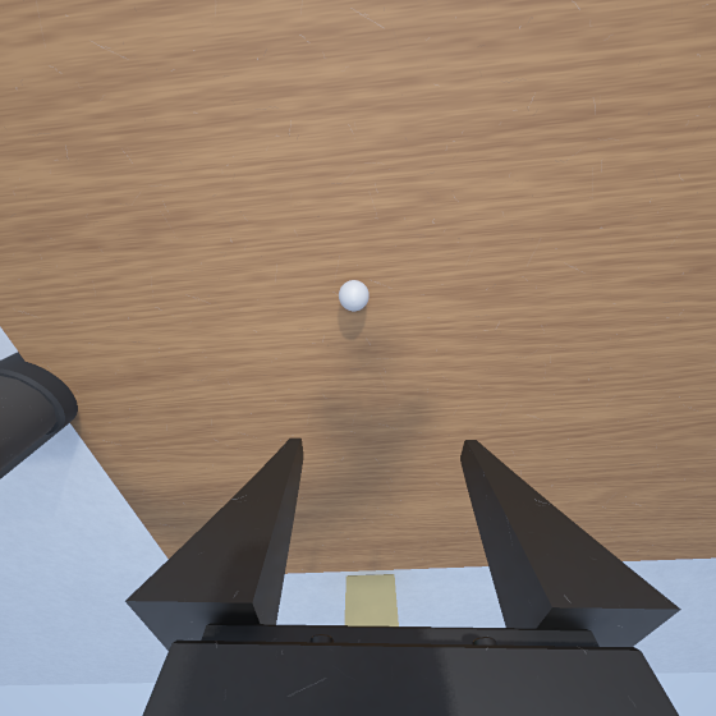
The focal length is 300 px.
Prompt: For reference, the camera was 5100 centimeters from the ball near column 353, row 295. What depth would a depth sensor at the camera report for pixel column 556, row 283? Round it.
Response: 27 centimeters

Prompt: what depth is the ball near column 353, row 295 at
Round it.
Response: About 25 centimeters, going by the photo. Is 5100 centimeters a typo?

